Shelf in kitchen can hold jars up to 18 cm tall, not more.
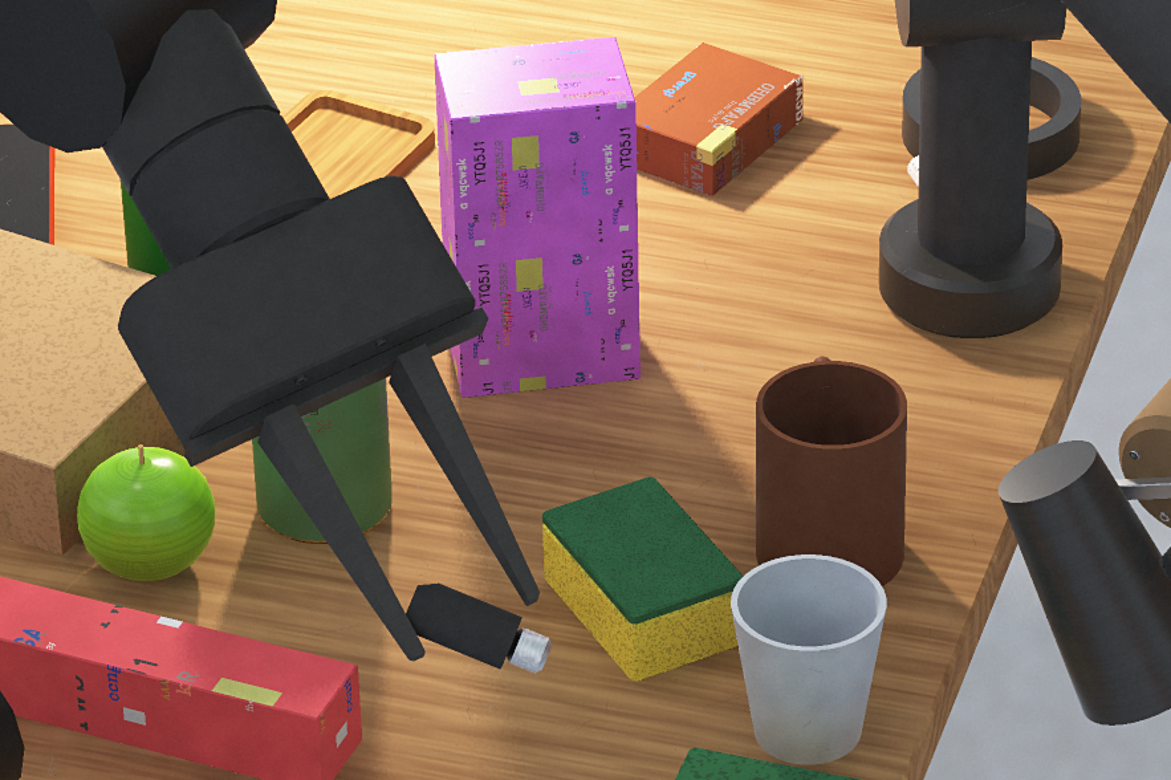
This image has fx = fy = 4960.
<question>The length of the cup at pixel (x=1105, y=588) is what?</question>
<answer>13 cm.</answer>
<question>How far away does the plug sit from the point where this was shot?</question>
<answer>180 cm.</answer>
